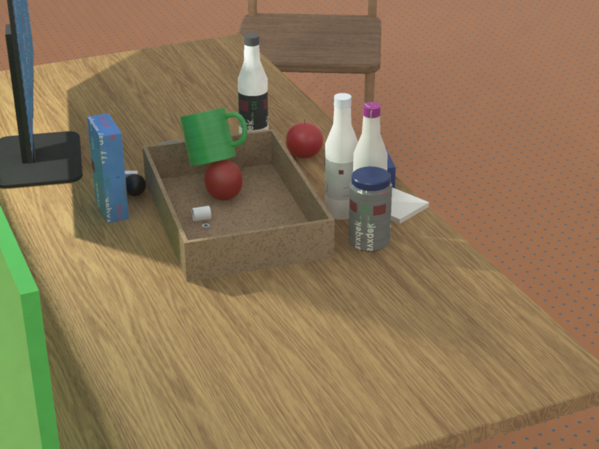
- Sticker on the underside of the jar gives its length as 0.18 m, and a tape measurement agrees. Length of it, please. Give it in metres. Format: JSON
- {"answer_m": 0.18}
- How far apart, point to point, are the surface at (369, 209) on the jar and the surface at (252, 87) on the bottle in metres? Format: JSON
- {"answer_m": 0.58}
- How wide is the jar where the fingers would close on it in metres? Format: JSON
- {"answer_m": 0.09}
